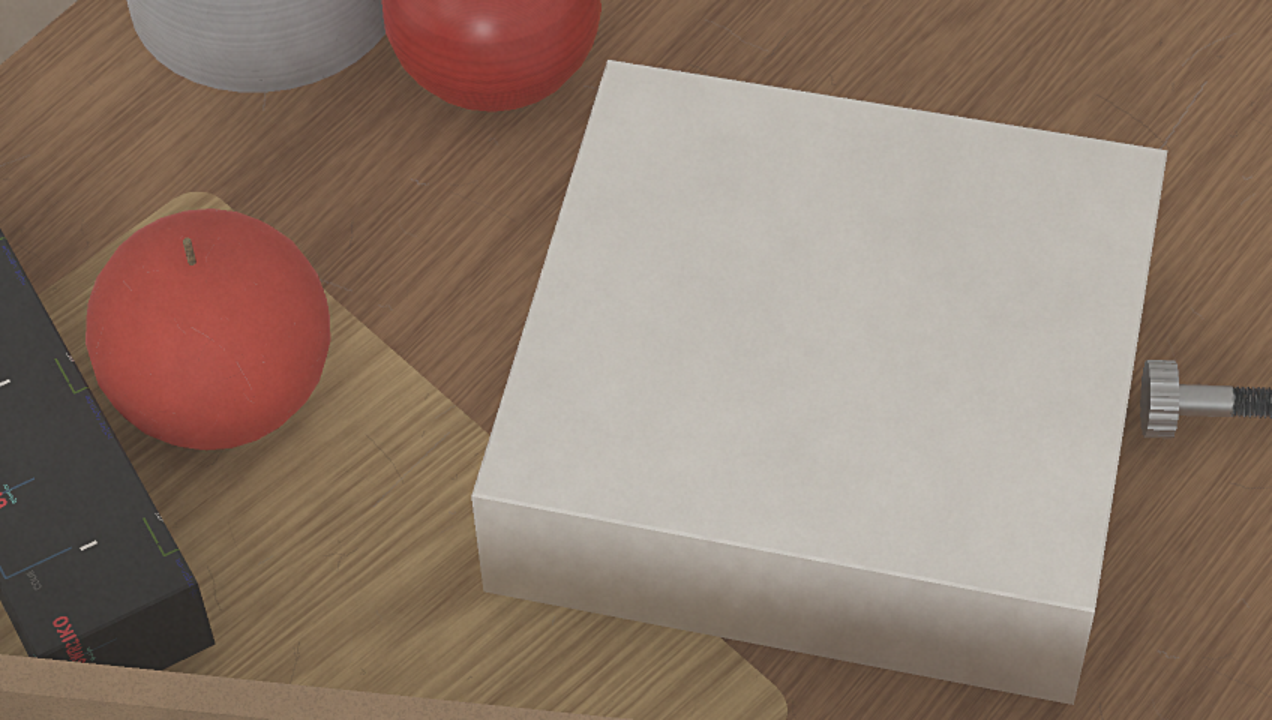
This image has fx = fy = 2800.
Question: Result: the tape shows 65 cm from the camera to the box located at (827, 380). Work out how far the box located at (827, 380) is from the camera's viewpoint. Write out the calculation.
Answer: Distance ≈ 65.0 cm, as given
No estimate is needed, so the answer is 65.0 cm.
